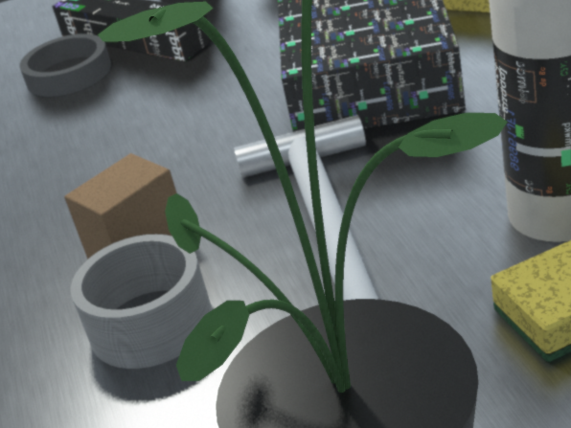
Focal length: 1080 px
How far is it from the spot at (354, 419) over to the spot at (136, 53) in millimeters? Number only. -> 739
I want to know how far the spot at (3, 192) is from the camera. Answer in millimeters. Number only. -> 985
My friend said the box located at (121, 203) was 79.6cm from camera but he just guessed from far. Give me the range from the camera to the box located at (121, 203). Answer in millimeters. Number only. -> 811
